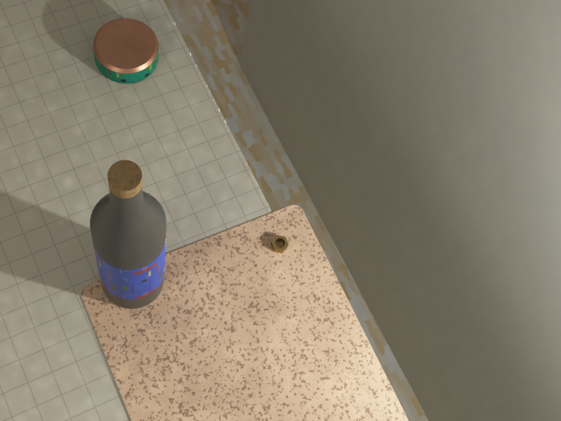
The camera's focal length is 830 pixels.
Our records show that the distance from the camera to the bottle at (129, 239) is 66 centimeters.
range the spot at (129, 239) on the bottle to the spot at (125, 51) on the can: 30.5 centimeters
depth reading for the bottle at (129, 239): 66 centimeters
